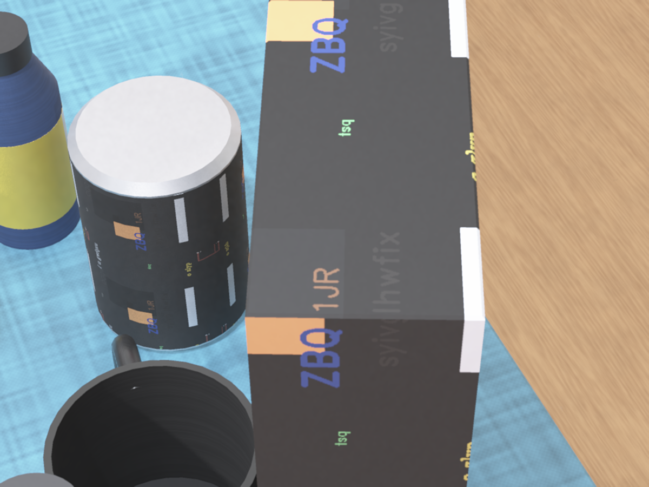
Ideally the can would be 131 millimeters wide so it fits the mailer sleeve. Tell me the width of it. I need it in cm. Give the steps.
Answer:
Distance from the camera ~ 66.2 cm
Endpoints: (80, 219), (246, 207)
Apparent span = sqrt((246 - 80)**2 + (219 - 207)**2) = 166 px
Focal length ~ 1520 px
Physical span = distance from the camera * apparent span / focal length = 66.2 * 166 / 1520 = 7.2 cm
